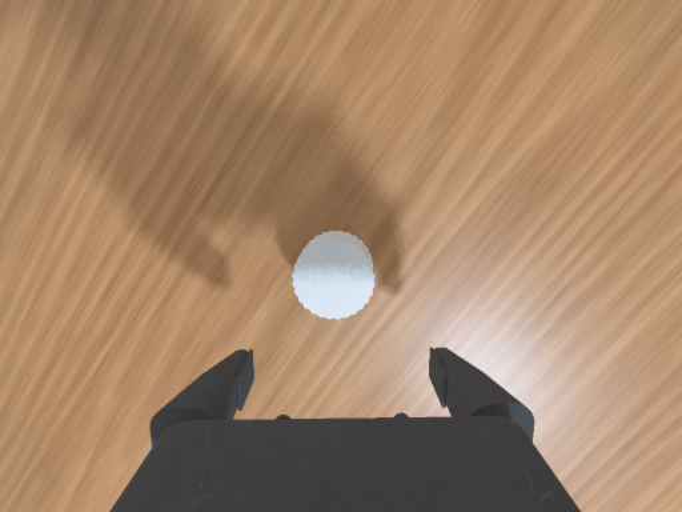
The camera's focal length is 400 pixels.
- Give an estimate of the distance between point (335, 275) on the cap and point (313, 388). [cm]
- ~7.6 cm.
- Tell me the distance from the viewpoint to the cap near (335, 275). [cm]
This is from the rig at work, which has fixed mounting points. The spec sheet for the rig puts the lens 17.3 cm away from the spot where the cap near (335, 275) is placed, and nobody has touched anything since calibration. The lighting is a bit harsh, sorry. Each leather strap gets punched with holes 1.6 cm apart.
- 17.3 cm.
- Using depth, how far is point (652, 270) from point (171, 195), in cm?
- ~23.3 cm.
